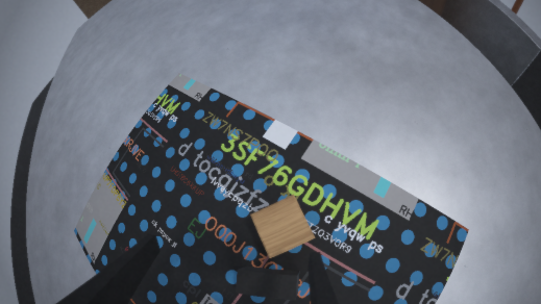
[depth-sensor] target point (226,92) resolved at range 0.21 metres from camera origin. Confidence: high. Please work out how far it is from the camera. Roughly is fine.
0.21 metres
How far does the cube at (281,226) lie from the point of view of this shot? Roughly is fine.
0.12 metres
